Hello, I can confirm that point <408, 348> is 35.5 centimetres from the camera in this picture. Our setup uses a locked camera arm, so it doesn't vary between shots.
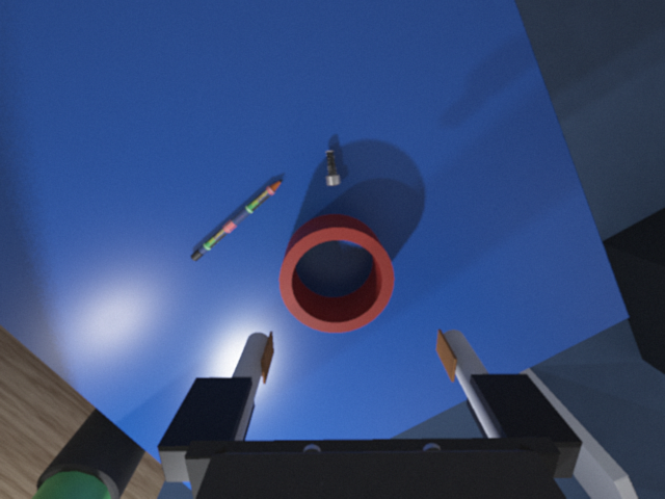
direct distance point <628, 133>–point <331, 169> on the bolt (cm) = 144.3
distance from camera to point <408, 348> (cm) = 35.5
